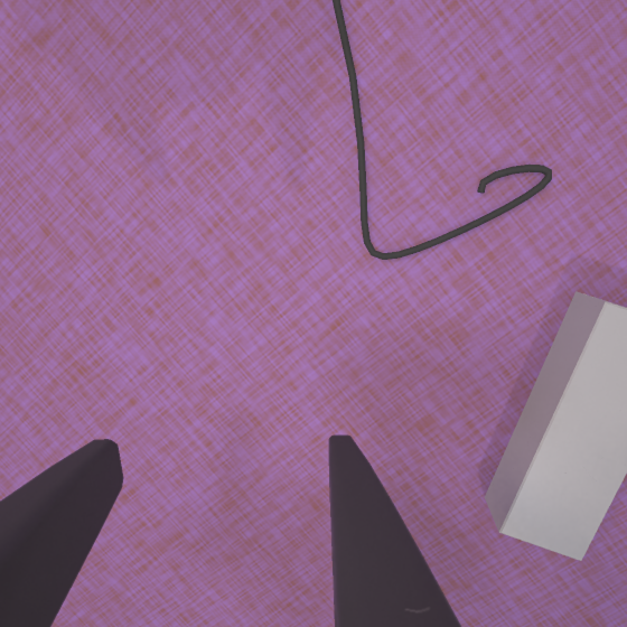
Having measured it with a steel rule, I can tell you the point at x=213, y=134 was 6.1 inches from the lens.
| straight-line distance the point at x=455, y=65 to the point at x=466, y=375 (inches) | 3.9 |
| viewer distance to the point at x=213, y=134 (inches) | 6.1 |
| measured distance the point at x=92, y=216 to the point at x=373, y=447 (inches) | 5.1 |
